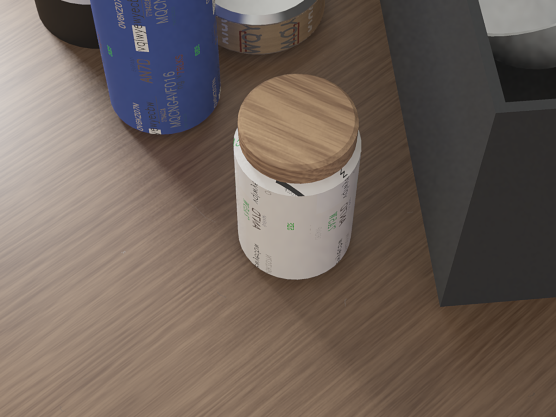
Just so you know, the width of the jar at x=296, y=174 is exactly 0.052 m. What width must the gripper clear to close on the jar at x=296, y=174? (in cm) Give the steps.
Physical size = 5.2 cm (your figure)
There's nothing to calculate: the width is 5.2 cm.
